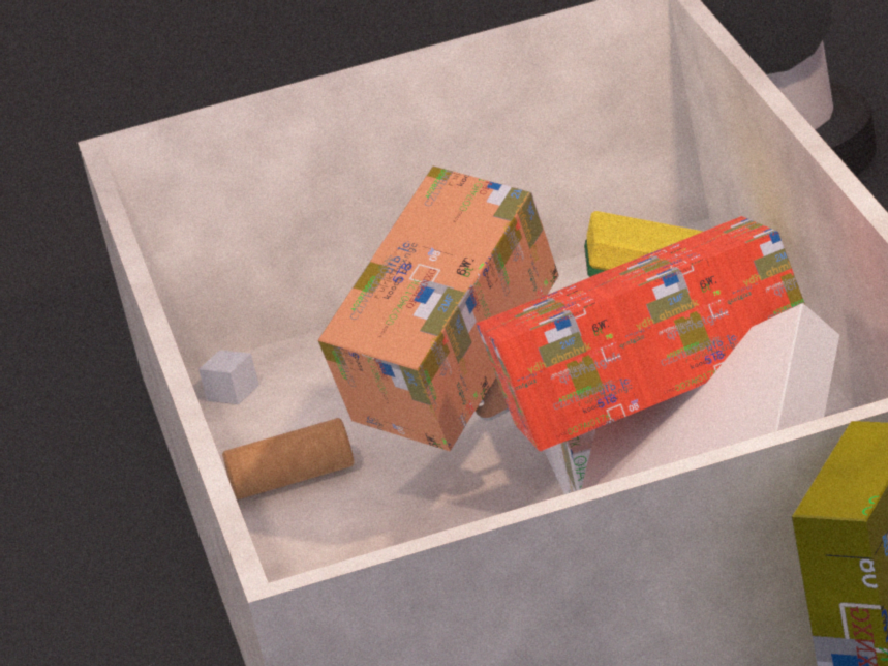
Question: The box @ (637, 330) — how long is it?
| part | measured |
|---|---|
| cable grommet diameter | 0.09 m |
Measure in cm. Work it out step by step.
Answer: Distance from the camera: about 184.3 cm
Edges: (502, 389), (793, 272)
Span in pixels = sqrt((793 - 502)^2 + (389 - 272)^2) = 314 px
Focal length: about 3440 px
Actual span = distance from the camera * span in pixels / focal length = 184.3 * 314 / 3440 = 16.8 cm
